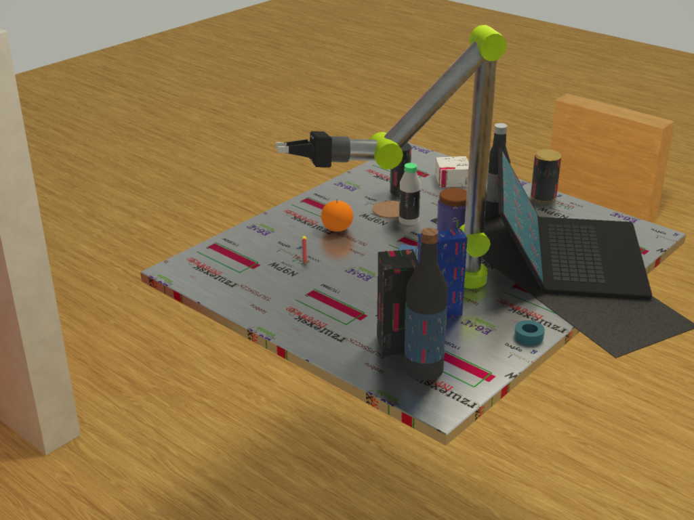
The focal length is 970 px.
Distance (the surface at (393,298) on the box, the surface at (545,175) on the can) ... 0.78 metres
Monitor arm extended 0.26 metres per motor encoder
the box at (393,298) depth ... 1.85 metres
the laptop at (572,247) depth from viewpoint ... 2.25 metres
